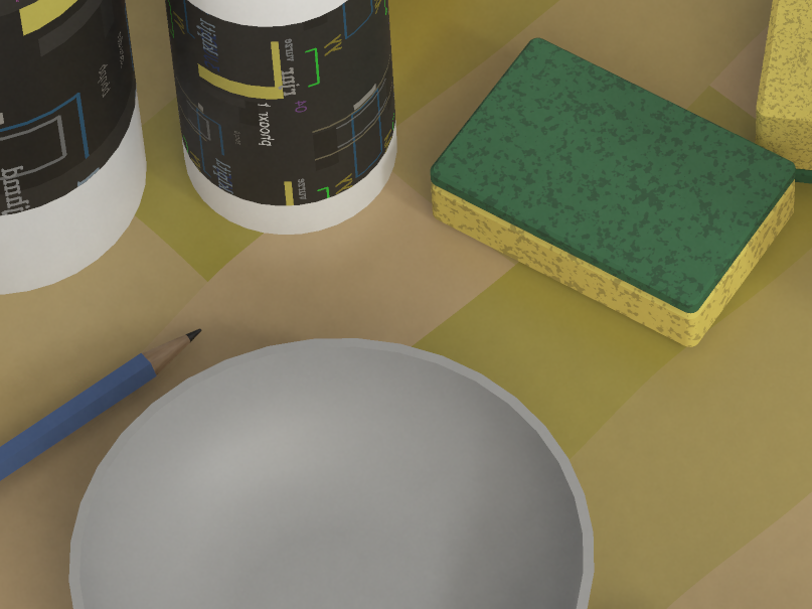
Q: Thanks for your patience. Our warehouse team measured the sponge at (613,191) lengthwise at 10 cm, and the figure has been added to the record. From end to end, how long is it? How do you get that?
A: True size ≈ 10.0 cm (your figure)
No estimate is needed, so the answer is 10.0 cm.
